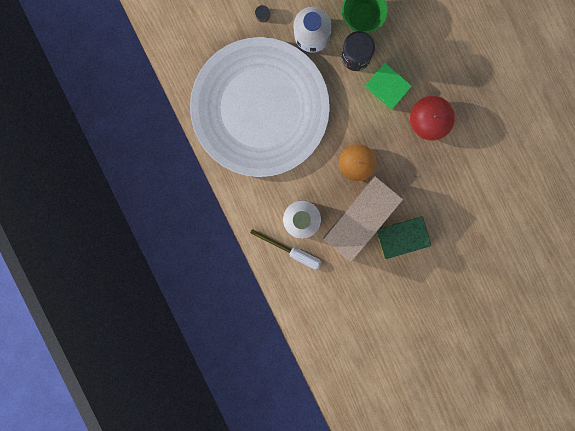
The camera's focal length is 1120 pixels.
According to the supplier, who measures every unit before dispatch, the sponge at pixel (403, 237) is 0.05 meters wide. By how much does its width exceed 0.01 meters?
It works out to 0.04 meters.
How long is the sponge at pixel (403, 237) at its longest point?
It's 0.08 meters long.
